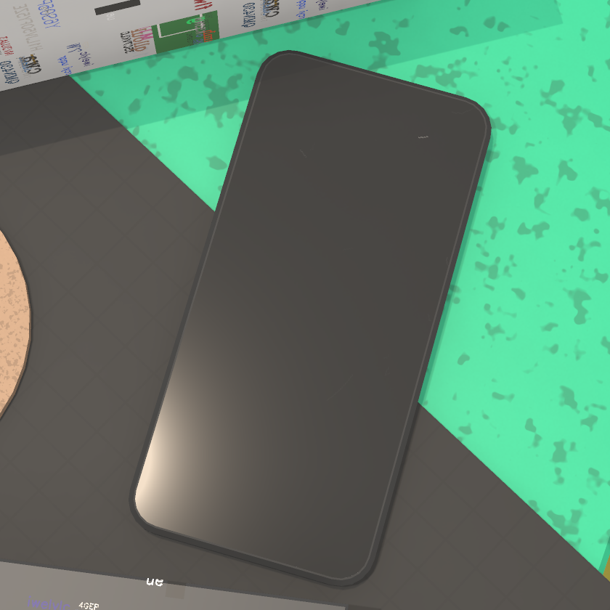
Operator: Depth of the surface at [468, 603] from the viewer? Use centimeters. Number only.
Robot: 49.8
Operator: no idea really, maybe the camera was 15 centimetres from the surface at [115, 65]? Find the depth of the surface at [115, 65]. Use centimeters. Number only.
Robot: 53.1
